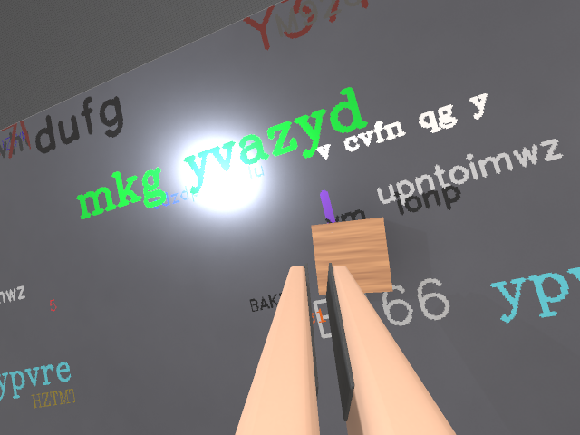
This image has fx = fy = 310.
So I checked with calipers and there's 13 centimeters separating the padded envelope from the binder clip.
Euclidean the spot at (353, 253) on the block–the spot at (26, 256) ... 27 centimeters
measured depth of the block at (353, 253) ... 15 centimeters
